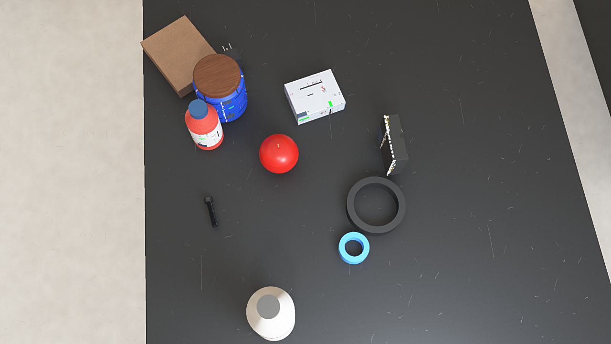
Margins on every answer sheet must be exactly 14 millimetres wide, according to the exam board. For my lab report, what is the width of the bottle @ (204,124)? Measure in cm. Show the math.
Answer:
Distance from the camera ≈ 90.4 cm
Endpoints: (188, 129), (218, 119)
Apparent span = √((218 - 188)² + (129 - 119)²) = 32 px
Focal length ≈ 550 px
Physical span = distance from the camera · apparent span / focal length = 90.4 · 32 / 550 = 5.3 cm
